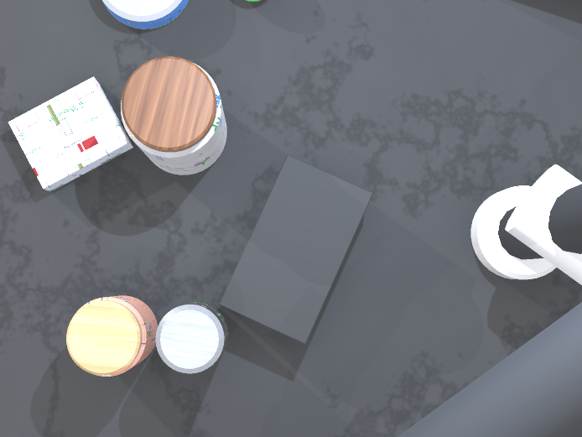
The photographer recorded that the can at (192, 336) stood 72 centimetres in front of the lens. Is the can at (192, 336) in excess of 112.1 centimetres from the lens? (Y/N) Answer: N.
